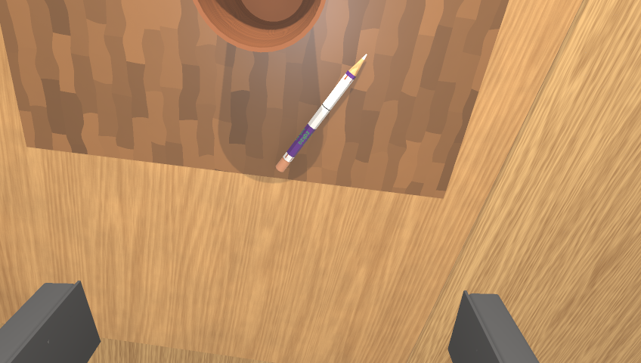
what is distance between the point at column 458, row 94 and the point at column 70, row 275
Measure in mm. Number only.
489

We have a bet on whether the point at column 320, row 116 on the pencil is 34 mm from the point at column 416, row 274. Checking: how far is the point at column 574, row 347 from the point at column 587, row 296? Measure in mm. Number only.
284

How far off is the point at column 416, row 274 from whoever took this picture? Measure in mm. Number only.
452

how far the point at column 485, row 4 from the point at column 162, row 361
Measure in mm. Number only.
1710

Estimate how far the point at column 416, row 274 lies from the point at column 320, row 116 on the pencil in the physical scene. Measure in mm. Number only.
237

